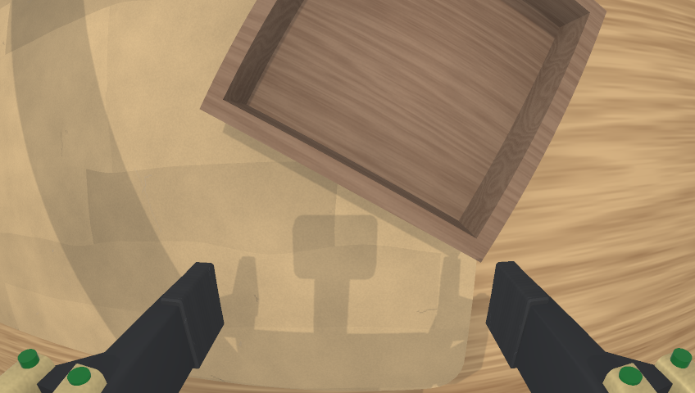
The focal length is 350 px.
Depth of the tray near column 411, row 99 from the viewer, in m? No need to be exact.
around 0.13 m
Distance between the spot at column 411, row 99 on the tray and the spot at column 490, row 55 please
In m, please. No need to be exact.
around 0.04 m
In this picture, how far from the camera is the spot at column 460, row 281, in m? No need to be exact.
around 0.15 m
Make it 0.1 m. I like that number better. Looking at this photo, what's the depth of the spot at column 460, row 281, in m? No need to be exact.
around 0.15 m
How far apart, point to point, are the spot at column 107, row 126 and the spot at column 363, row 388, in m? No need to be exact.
around 0.18 m
